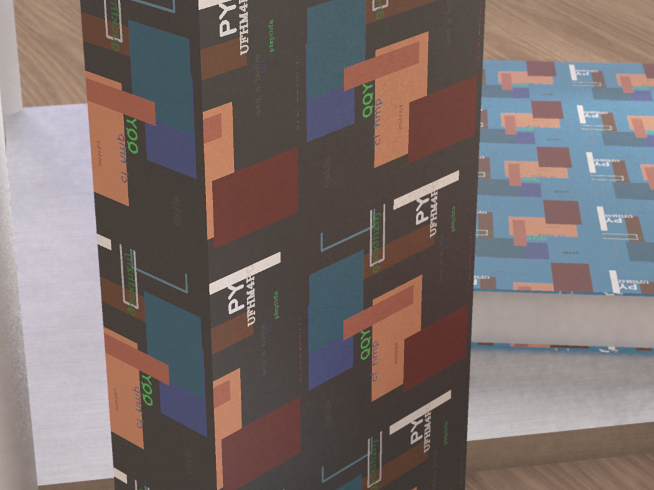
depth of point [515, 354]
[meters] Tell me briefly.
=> The camera is 0.522 m from point [515, 354].
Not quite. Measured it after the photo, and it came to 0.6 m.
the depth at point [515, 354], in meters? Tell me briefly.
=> That's 0.6 m.
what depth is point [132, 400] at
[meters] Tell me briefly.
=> The camera is 0.423 m from point [132, 400].
